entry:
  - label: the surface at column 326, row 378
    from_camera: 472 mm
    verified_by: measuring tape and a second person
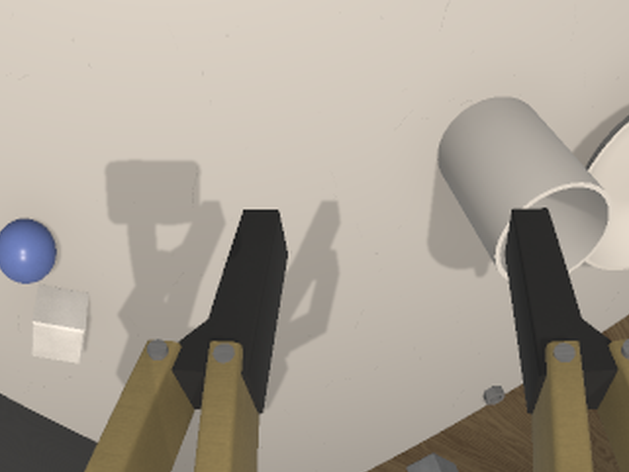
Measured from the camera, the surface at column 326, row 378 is 472 mm away.
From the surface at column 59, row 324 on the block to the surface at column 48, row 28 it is 169 mm.
